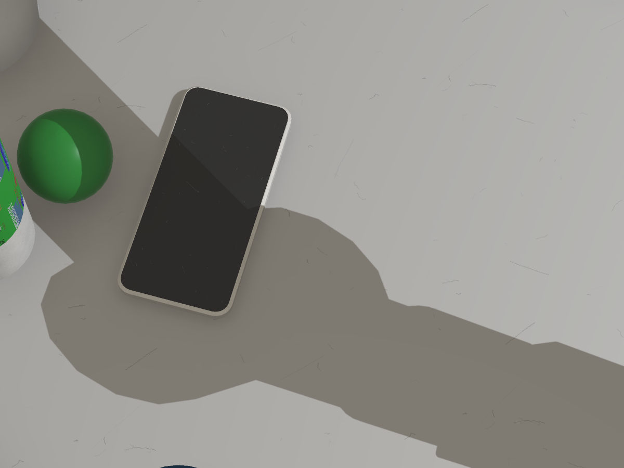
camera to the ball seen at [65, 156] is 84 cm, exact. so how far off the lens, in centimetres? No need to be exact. 84
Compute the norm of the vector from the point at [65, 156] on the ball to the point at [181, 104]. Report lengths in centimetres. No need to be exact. 10
